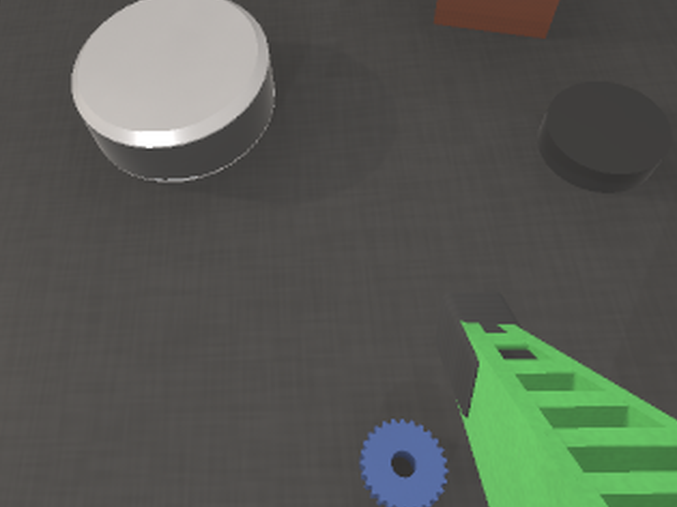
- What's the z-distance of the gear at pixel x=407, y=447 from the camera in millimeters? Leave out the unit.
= 210
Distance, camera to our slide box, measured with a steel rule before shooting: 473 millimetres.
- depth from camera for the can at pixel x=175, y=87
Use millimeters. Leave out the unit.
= 241
